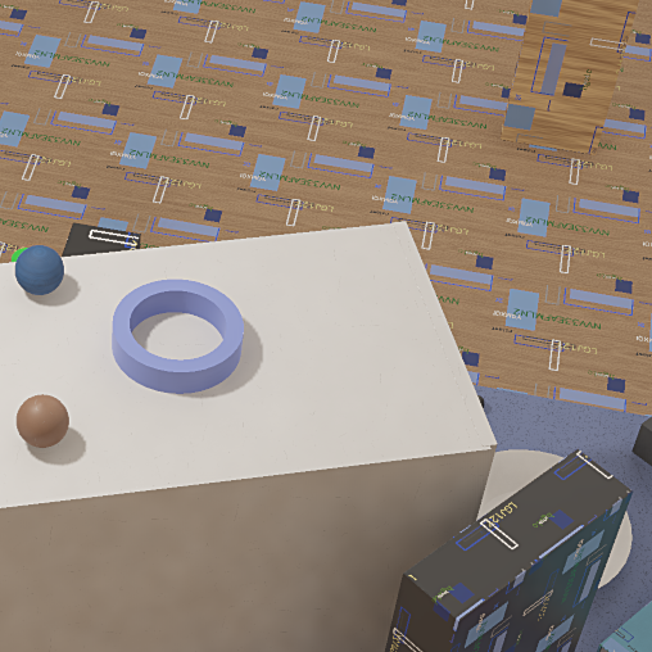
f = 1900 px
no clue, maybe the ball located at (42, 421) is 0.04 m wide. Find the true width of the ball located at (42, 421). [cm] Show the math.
Distance from the camera ≈ 140.2 cm
Edge pixels: (16, 420), (68, 420)
Size in the image = 68 - 16 = 52 px
Physical size = distance from the camera · size in the image / focal length = 140.2 · 52 / 1900 = 3.8 cm
